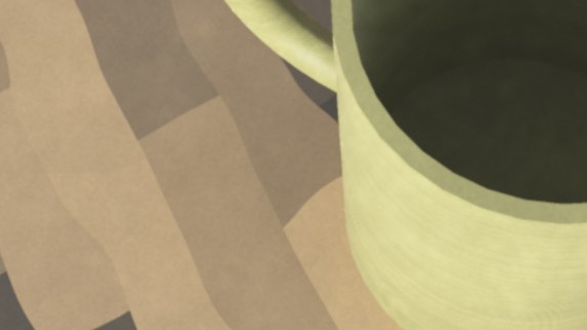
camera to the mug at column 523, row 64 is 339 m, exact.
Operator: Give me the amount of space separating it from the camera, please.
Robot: I think there's been a mix-up: it looks like 339 millimetres, not 339 m.
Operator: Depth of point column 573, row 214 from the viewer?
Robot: 229 millimetres.
